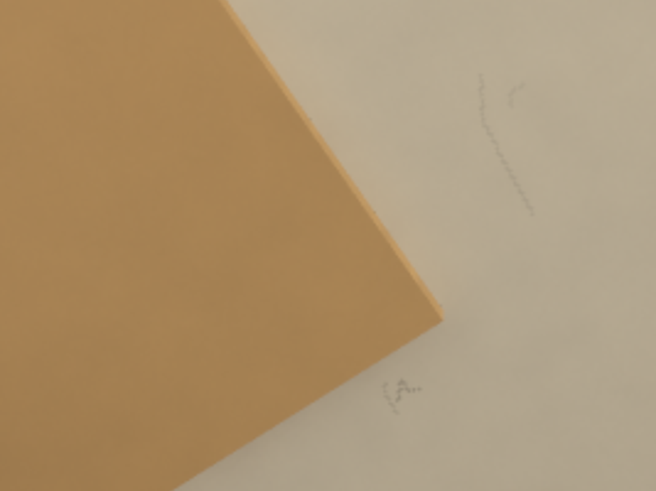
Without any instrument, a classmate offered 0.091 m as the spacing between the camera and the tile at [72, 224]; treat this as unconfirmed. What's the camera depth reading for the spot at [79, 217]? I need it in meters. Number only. 0.114
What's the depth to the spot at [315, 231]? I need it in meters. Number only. 0.11
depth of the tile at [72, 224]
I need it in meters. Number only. 0.115
